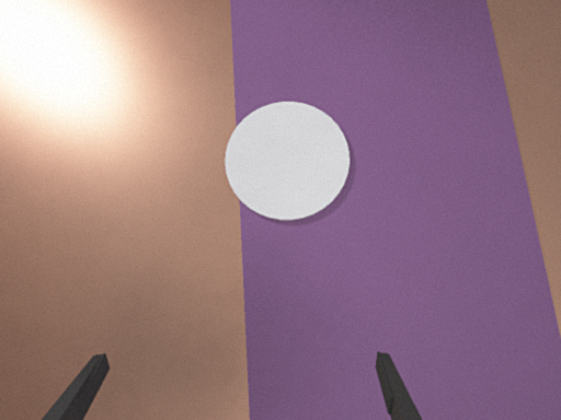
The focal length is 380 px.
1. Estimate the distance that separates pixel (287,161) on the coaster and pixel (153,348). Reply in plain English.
0.162 m
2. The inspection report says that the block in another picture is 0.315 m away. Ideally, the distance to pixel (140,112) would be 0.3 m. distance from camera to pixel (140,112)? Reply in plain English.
About 0.299 m from the camera.
